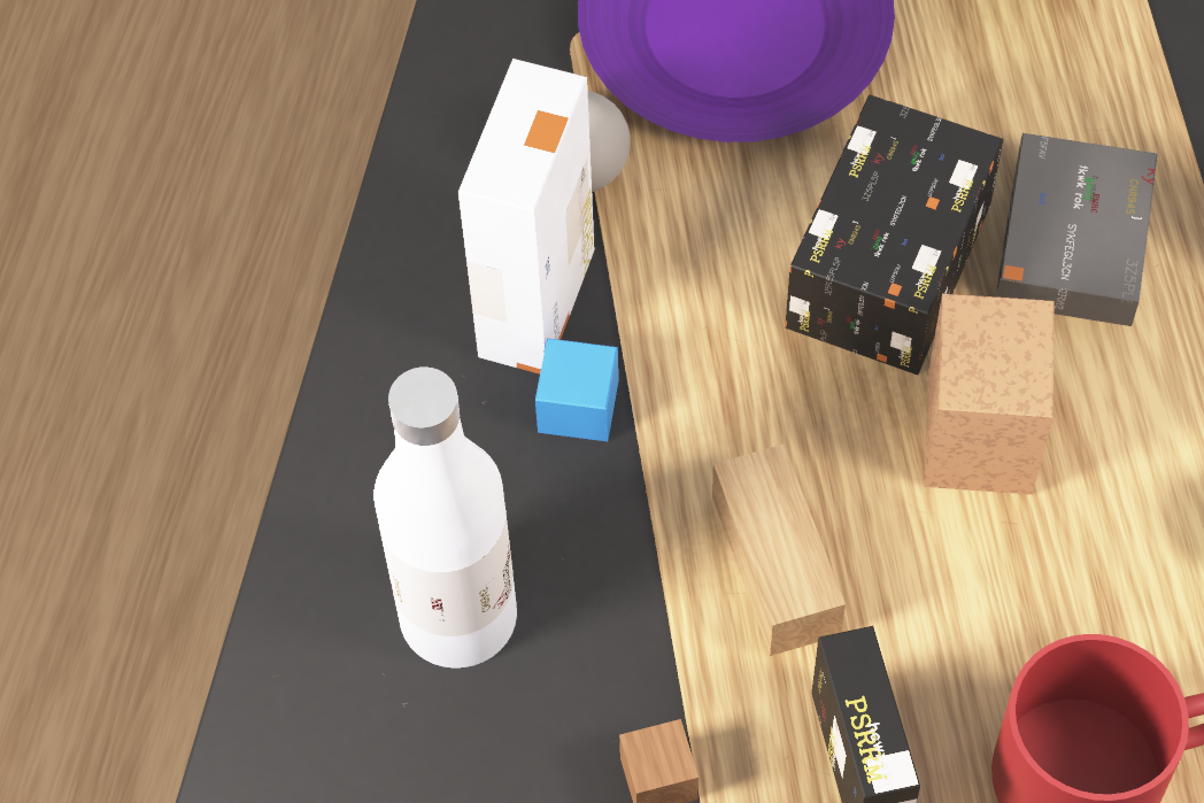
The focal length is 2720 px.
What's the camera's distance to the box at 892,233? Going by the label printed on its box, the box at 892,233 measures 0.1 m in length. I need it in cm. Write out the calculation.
Real span = 10.0 cm, as given
Endpoints: (842, 347), (939, 119)
Span in pixels = sqrt((939 - 842)^2 + (347 - 119)^2) = 248 px
Distance = focal length * real span / span in pixels = 2720 * 10.0 / 248 = 109.7 cm
